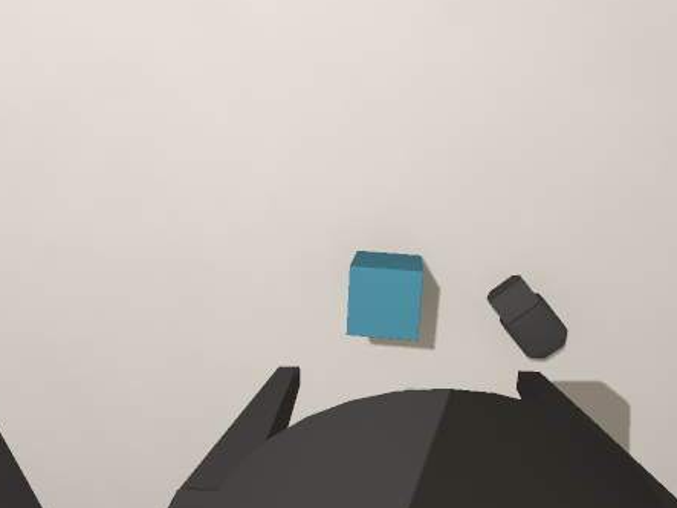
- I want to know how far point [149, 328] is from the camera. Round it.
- Approximately 29 cm.
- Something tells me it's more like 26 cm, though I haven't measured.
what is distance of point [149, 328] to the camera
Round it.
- Approximately 29 cm.
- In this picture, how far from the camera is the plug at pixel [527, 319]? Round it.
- Approximately 23 cm.
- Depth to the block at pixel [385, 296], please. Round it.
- Approximately 22 cm.
